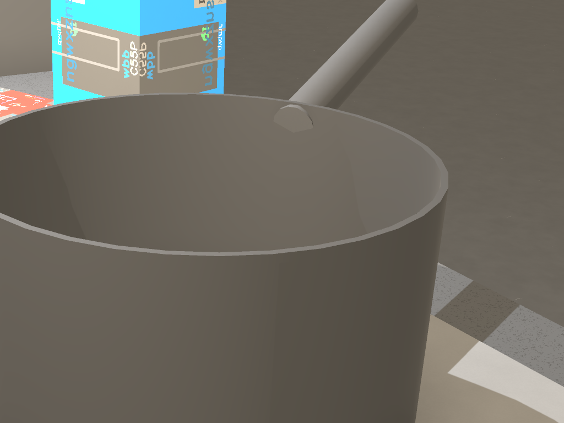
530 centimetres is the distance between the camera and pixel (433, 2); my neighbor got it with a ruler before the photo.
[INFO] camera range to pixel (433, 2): 530 centimetres
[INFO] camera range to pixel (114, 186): 52.5 centimetres
